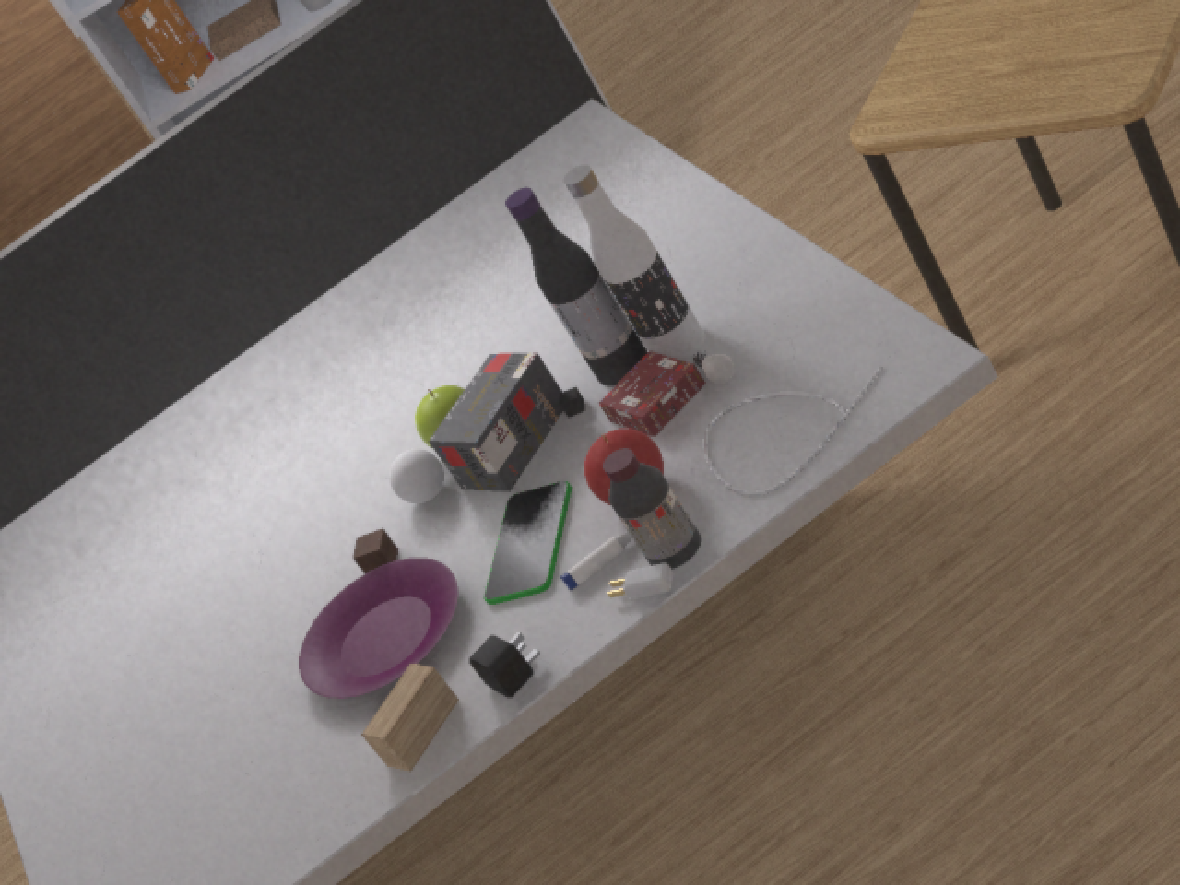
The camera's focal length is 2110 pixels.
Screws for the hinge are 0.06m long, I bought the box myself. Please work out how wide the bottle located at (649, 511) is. 0.05m
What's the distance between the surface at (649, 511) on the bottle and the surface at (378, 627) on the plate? 0.34m
